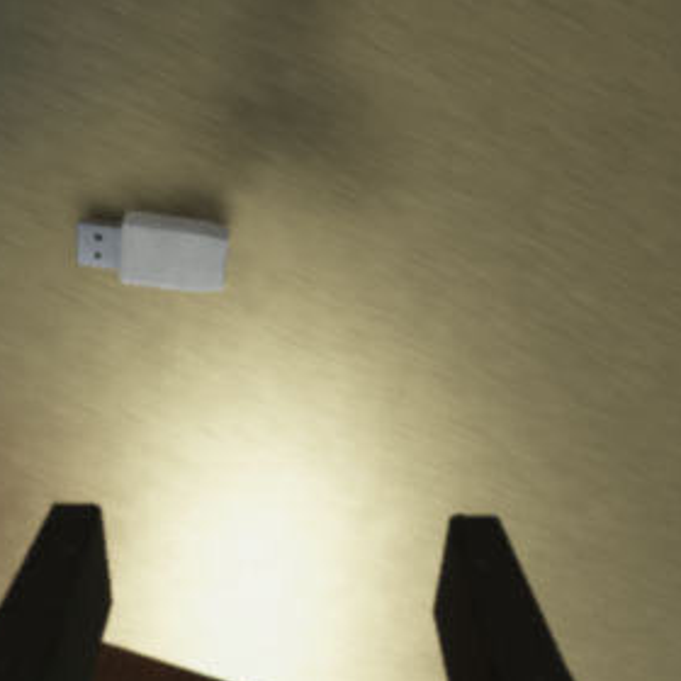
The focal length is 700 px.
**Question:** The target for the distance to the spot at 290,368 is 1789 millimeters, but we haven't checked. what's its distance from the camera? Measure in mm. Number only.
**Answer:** 209

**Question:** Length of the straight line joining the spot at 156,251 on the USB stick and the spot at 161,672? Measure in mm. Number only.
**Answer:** 592

